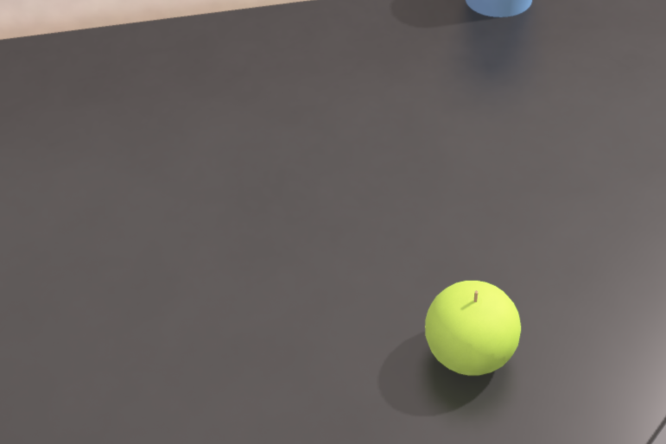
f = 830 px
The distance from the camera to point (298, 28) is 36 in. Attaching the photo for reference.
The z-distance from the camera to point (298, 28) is 36 in.
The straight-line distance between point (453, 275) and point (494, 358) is 4.4 in.
